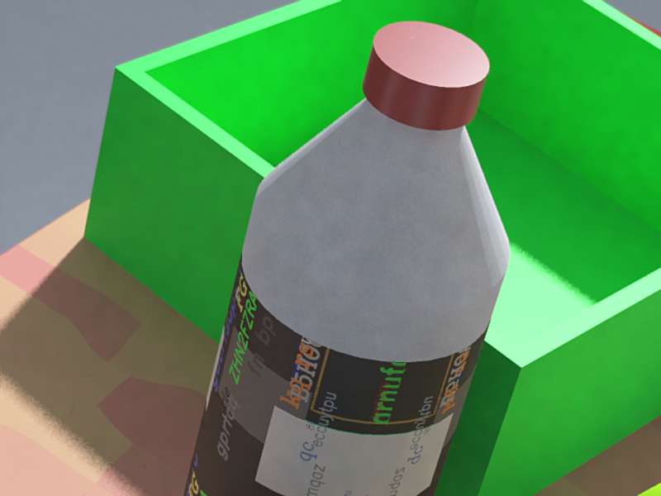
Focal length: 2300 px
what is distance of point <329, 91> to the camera 33.1 inches
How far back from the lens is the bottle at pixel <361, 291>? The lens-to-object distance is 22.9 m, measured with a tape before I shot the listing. About 22.9 inches, going by the photo. Is 22.9 m a typo?
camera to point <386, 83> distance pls 22.5 inches
